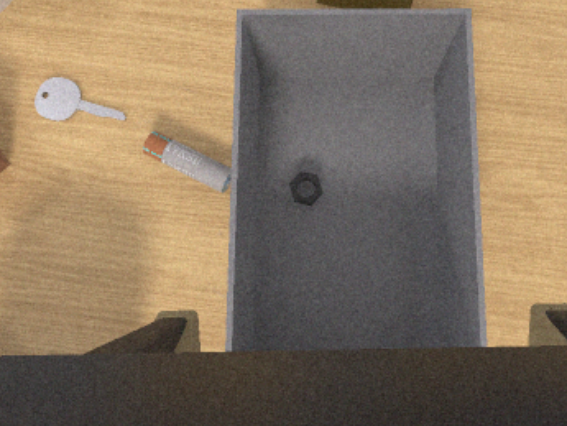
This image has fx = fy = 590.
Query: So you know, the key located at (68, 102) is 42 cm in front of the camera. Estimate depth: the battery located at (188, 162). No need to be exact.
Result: 39 cm.
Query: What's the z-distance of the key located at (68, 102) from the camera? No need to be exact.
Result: 42 cm.
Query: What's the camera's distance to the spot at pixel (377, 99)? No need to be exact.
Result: 41 cm.
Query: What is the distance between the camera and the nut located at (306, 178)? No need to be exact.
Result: 39 cm.
